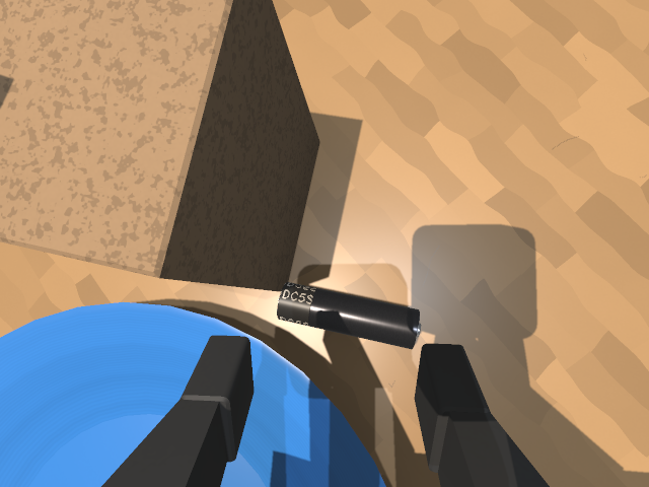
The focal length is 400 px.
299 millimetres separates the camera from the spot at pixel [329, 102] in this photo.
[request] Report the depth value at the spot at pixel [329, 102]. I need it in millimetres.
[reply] According to the information above, 299 millimetres.
